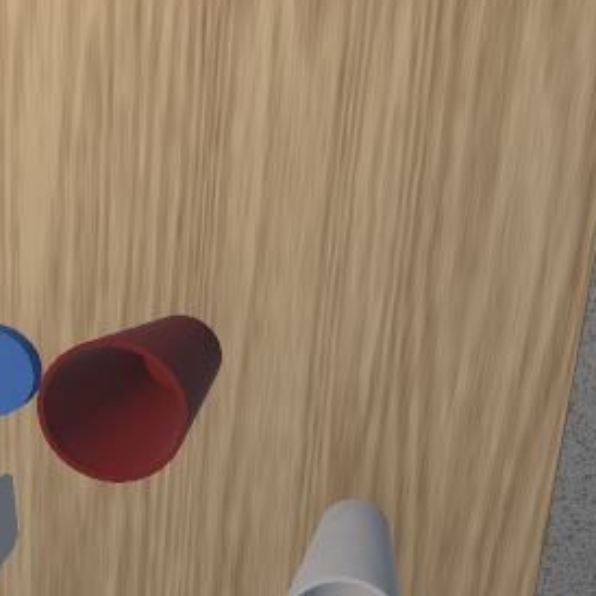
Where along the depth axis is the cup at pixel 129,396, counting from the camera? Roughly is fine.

45 cm.

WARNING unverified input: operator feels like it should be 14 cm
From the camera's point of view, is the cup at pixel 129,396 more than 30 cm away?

Yes.

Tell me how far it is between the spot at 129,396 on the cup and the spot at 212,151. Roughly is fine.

15 cm.

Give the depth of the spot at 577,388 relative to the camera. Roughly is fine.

119 cm.

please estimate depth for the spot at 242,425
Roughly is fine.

48 cm.

